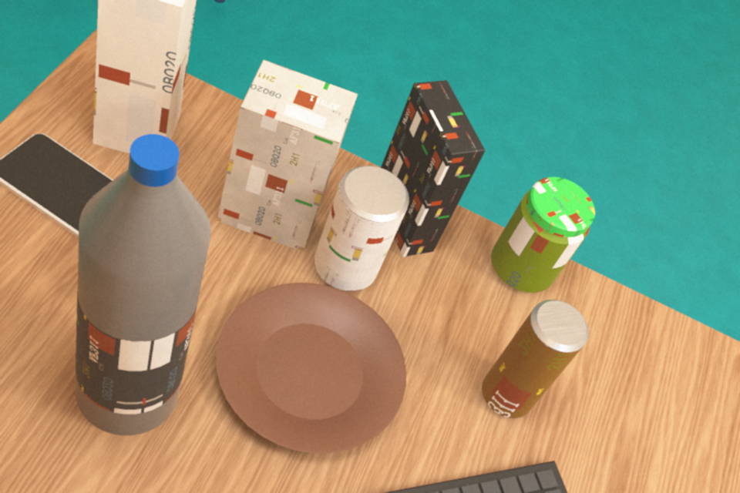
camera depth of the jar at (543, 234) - 938 mm
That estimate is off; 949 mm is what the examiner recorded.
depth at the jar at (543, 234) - 949 mm
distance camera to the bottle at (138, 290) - 646 mm
